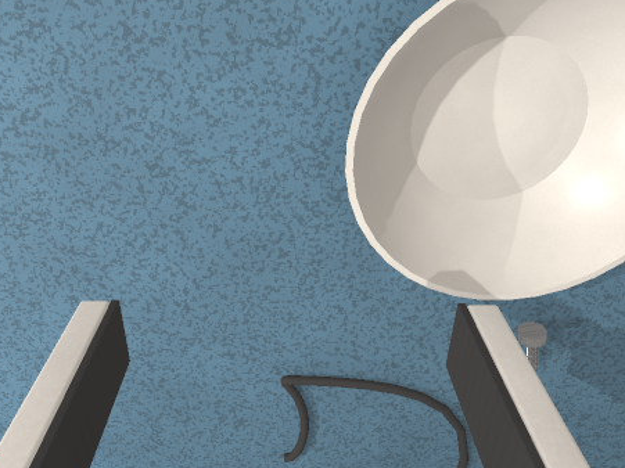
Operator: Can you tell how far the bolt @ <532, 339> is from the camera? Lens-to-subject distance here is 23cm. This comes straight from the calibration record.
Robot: 23cm
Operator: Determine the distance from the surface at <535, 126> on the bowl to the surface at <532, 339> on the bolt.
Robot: 9cm
